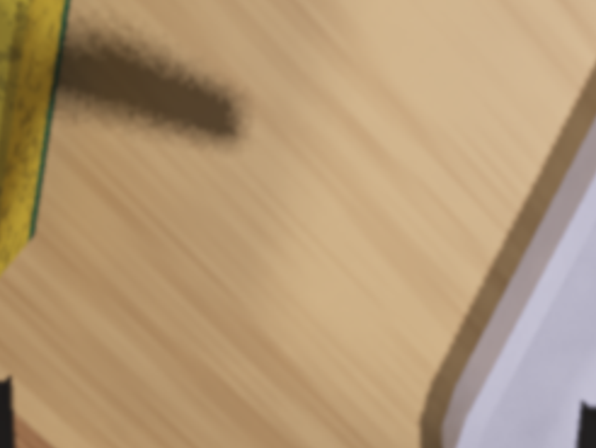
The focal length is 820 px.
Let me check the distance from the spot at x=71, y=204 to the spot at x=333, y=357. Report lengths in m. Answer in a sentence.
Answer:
Measured in 3D, the distance from the spot at x=71, y=204 to the spot at x=333, y=357 is 0.088 metres.
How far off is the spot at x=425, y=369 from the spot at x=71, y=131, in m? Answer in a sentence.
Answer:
The spot at x=71, y=131 and the spot at x=425, y=369 are 0.123 metres apart.
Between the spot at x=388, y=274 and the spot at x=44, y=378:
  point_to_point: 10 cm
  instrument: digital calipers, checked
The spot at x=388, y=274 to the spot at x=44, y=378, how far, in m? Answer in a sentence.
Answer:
The distance from the spot at x=388, y=274 to the spot at x=44, y=378 is 0.1 metres.
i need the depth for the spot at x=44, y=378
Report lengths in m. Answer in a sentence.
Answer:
The spot at x=44, y=378 is at a depth of 0.235 metres.
